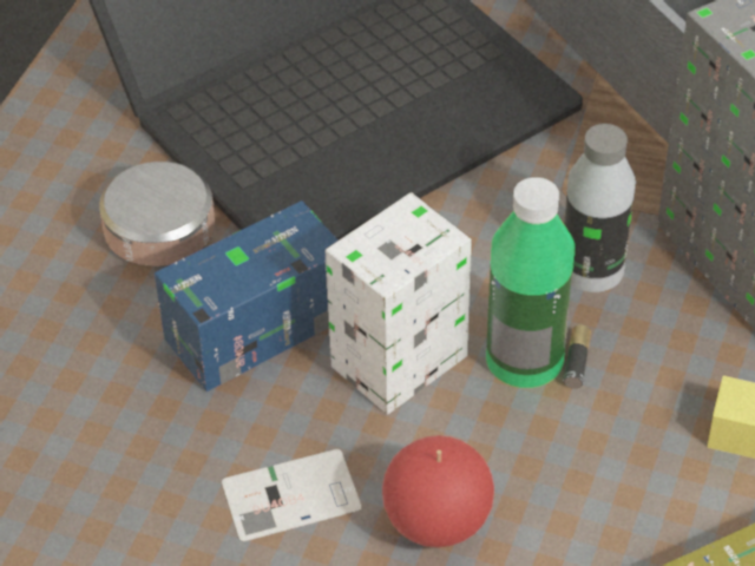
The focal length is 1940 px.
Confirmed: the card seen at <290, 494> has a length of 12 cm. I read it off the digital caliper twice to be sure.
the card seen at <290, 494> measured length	12 cm.
